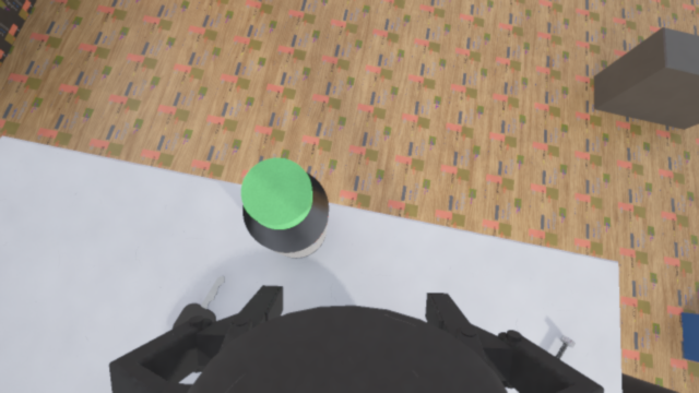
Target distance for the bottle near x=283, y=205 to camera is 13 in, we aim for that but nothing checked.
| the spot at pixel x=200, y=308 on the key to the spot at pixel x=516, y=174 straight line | 49.6 in |
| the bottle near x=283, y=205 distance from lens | 5.2 in |
